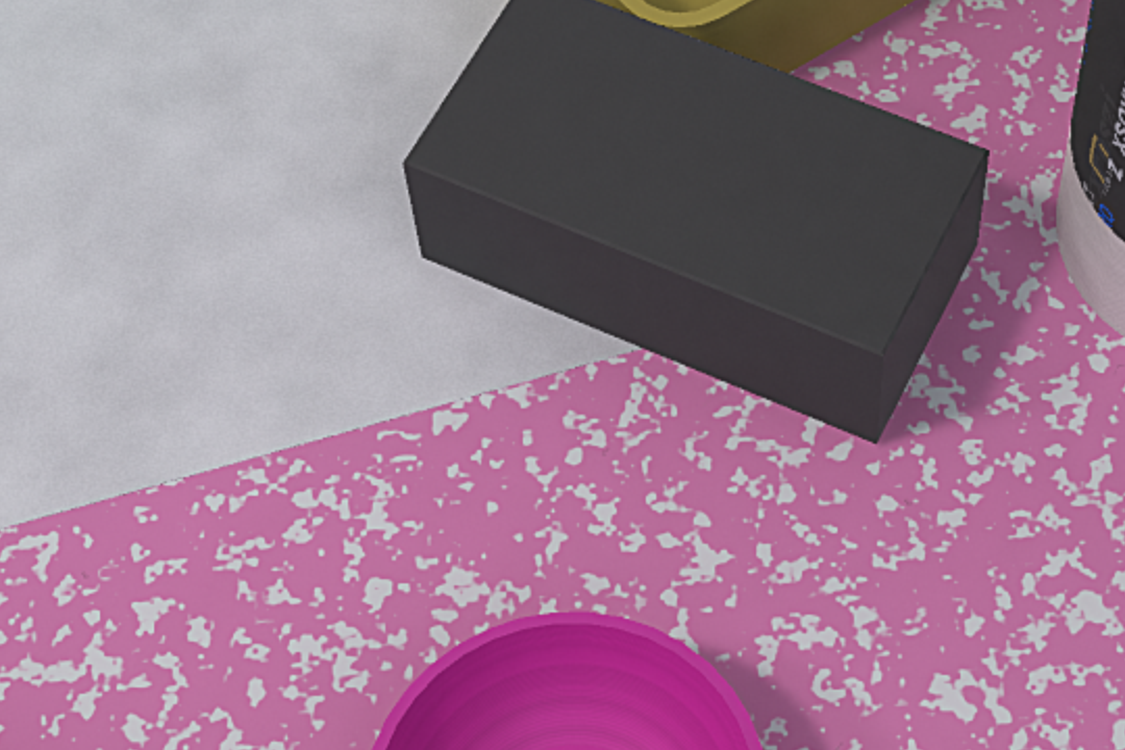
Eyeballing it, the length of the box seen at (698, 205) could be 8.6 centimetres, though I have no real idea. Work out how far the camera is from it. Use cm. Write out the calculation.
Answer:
Actual size ≈ 13.9 cm
Edge pixels: (446, 97), (947, 303)
Apparent size = √((947 − 446)² + (303 − 97)²) = 542 px
Focal length ≈ 2650 px
Distance = focal length × actual size / apparent size = 2650 × 13.9 / 542 = 68.0 cm
